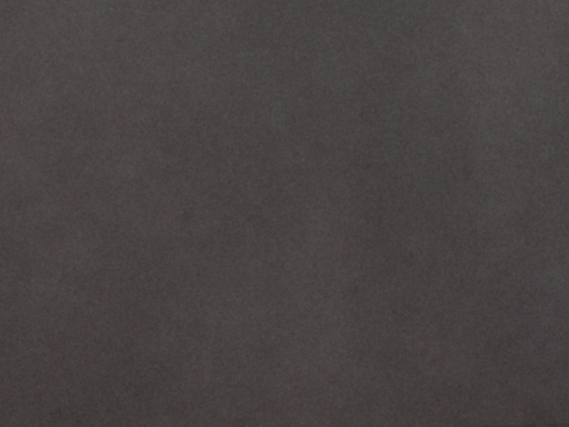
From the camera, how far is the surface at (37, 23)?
approx. 440 mm
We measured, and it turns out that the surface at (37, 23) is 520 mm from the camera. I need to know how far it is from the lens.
520 mm
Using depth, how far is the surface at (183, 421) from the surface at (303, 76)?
approx. 95 mm
